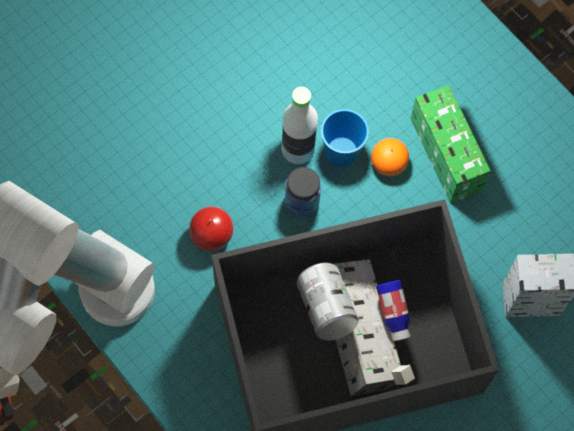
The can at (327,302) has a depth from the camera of 7.6 feet.
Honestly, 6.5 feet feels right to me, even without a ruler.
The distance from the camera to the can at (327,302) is 7.6 feet.
